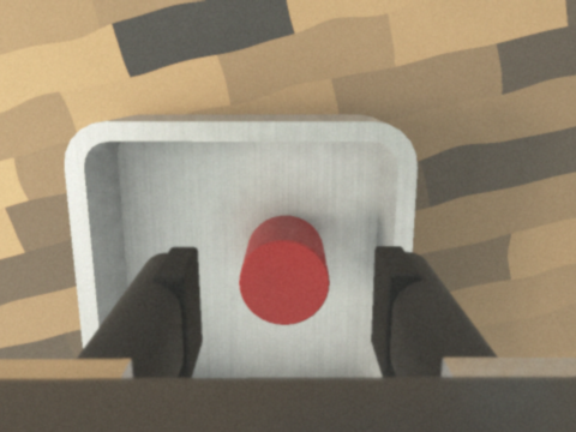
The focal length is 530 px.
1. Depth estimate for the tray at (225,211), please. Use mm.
226
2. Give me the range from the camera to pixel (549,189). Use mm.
226
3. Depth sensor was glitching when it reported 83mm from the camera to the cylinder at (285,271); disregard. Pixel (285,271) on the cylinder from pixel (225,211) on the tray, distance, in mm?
48
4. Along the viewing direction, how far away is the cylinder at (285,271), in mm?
193
